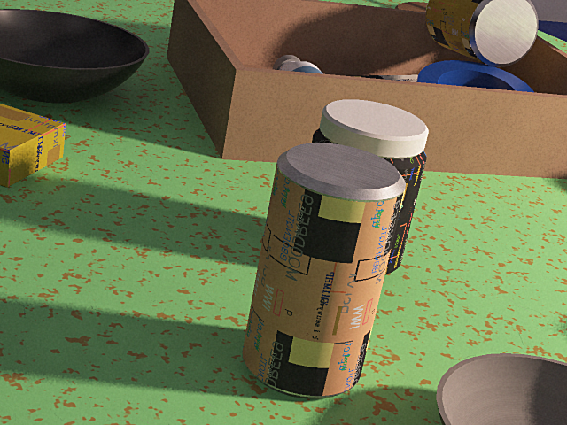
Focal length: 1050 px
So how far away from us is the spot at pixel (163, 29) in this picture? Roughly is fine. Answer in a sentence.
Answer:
Seen from the camera, the spot at pixel (163, 29) lies at a depth of 45 inches.
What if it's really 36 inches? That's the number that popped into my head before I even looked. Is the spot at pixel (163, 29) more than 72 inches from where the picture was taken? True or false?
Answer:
false
